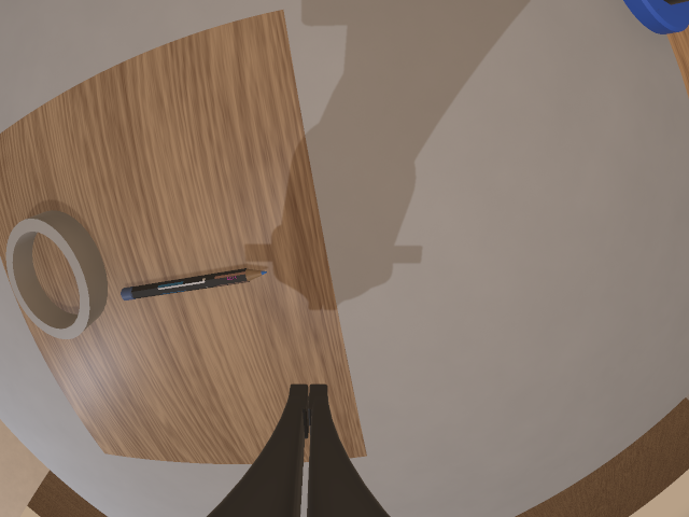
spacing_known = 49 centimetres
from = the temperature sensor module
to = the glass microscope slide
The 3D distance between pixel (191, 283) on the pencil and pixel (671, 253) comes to 39 centimetres.
